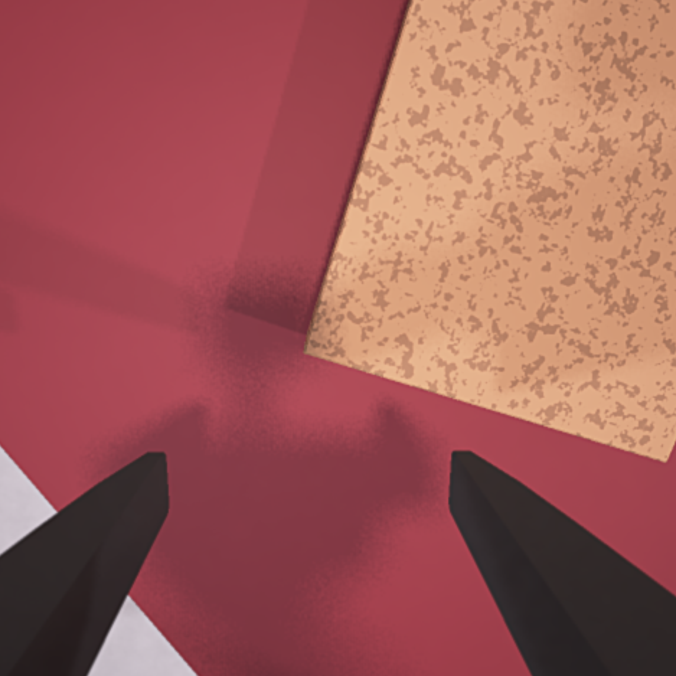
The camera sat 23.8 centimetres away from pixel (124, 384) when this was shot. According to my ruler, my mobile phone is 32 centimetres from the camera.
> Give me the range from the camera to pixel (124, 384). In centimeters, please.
23.8 centimetres
